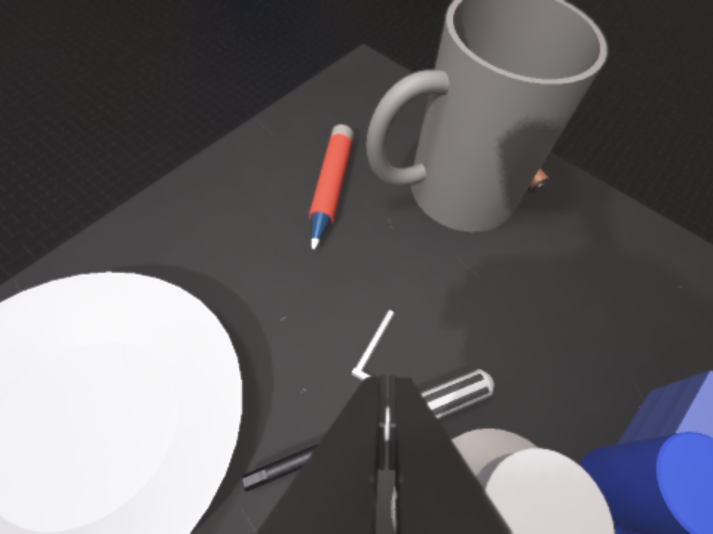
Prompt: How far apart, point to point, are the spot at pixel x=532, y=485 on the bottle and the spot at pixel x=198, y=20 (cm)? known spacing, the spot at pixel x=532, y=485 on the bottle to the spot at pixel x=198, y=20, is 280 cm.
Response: 280 cm

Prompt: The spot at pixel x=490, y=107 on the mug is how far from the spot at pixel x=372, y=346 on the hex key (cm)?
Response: 18 cm

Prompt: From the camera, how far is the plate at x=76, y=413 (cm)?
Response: 27.4 cm

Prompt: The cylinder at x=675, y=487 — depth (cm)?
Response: 18.9 cm

